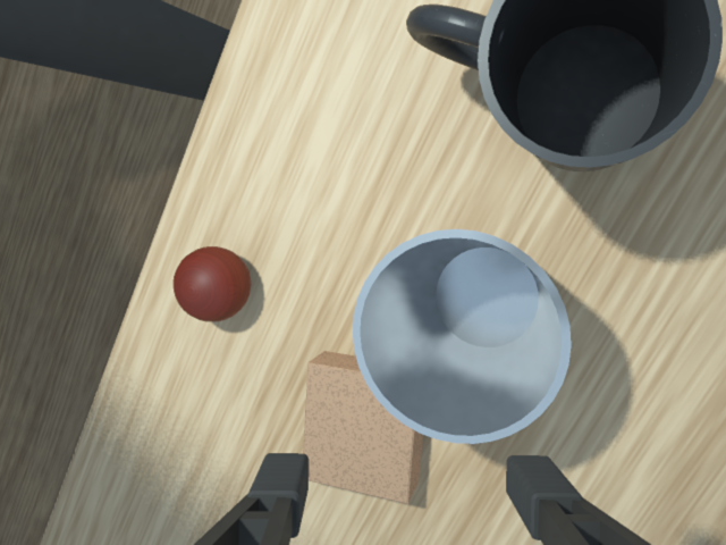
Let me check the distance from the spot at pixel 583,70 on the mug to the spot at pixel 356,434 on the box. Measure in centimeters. 20 centimetres
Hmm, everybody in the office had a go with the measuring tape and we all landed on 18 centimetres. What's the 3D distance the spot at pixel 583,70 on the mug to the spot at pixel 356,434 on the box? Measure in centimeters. 18 centimetres
